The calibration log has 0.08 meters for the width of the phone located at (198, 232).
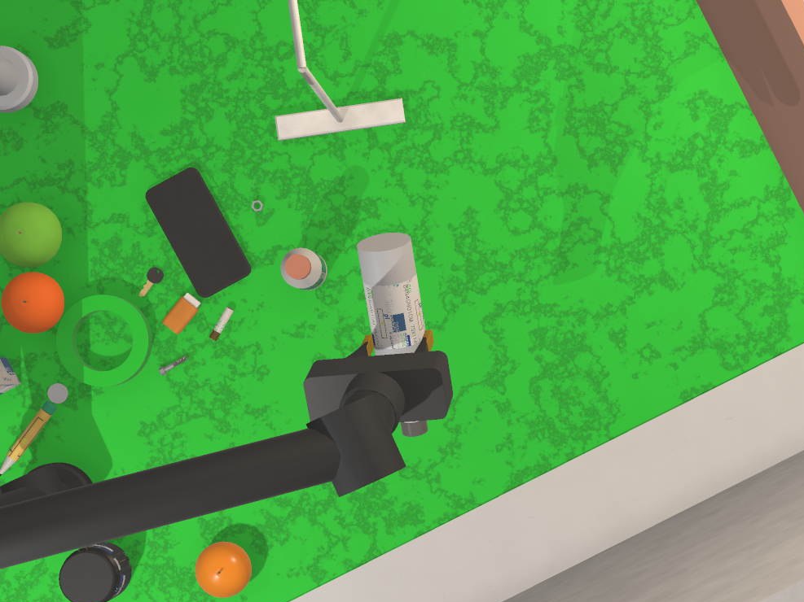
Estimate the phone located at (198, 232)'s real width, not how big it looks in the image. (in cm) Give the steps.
True size ≈ 8.0 cm (as stated)
So the width is 8.0 cm.
